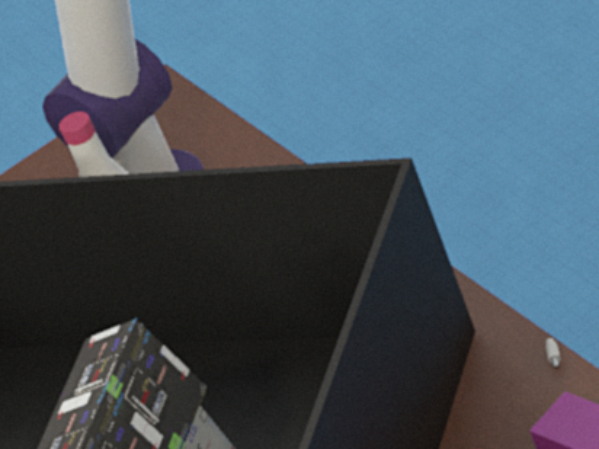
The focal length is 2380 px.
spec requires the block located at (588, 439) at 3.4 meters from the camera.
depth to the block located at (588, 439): 2.1 meters.
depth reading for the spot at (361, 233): 2.2 meters.
